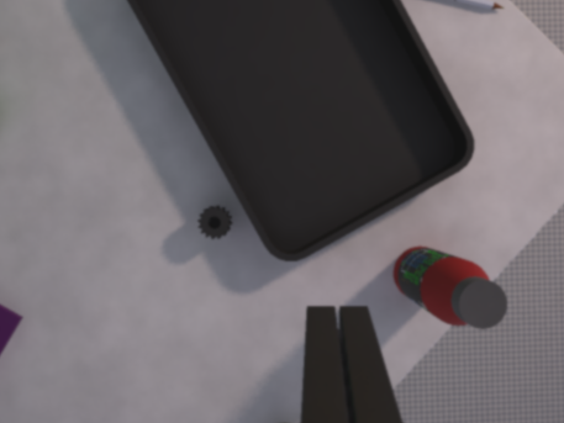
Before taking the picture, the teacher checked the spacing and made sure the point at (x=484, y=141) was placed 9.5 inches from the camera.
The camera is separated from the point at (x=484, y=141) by 9.5 inches.
